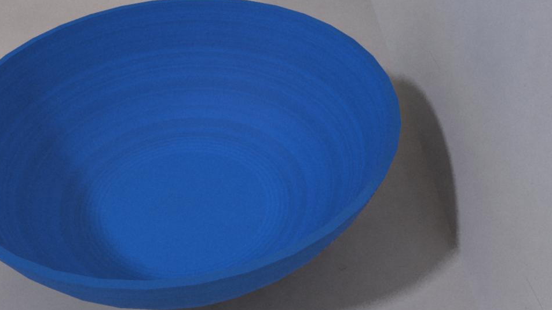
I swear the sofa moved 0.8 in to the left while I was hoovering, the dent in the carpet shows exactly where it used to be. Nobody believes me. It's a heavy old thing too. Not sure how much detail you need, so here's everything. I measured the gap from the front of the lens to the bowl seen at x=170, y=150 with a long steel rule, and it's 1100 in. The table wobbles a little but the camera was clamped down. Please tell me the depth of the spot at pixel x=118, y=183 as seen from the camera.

~10.9 in.

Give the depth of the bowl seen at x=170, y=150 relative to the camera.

1100 in can't be right. It looks like about 11.5 in.

